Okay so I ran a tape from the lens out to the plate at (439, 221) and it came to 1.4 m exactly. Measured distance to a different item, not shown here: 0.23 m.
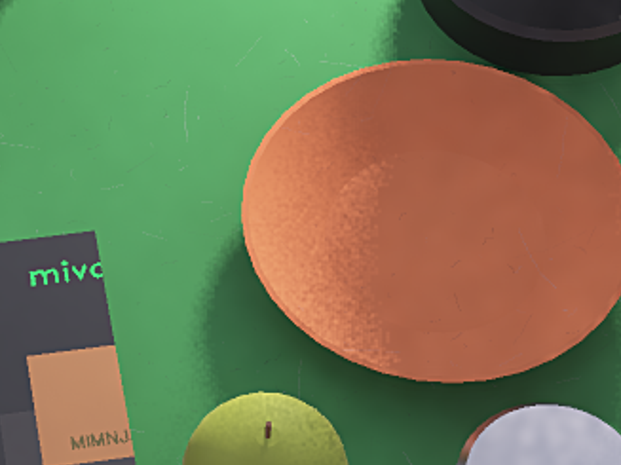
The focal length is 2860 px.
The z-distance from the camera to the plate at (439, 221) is 1.4 m.
